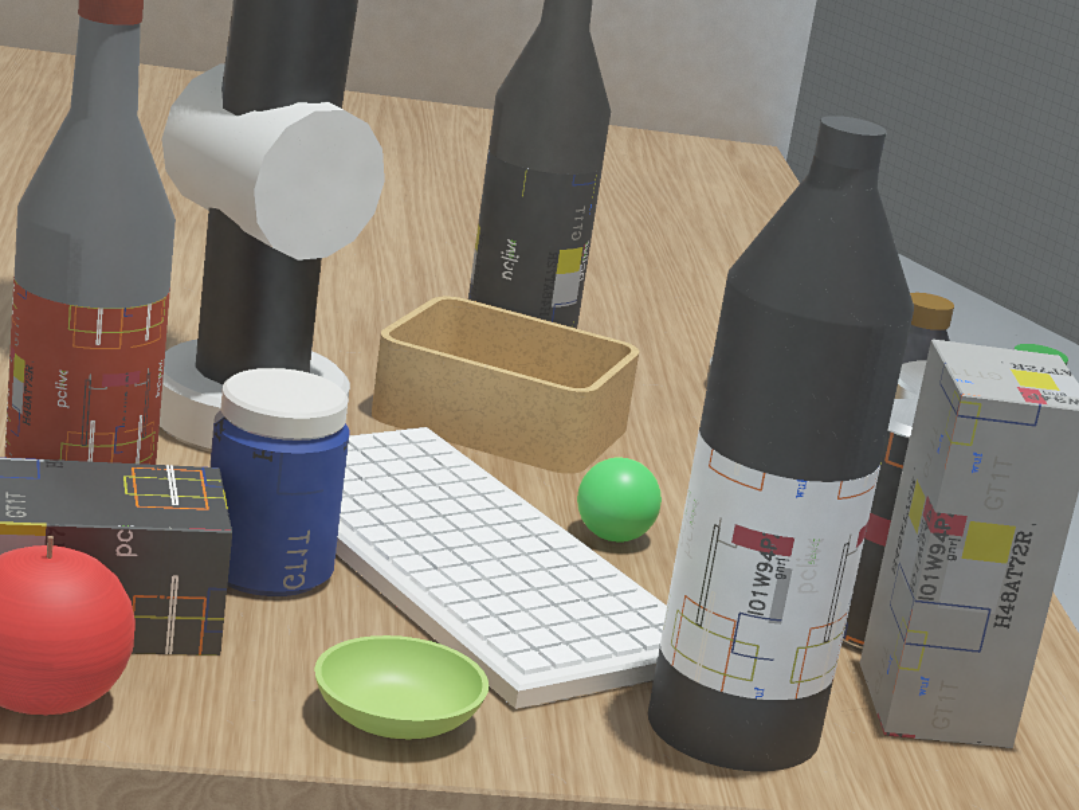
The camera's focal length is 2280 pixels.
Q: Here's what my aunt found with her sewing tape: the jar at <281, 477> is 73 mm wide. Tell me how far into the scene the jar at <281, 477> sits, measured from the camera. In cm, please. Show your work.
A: True span ≈ 7.3 cm, as given
Edge pixels: (221, 477), (343, 489)
Span in the image = √((343 - 221)² + (489 - 477)²) = 123 px
Distance = focal length · true span / span in the image = 2280 · 7.3 / 123 = 135.3 cm
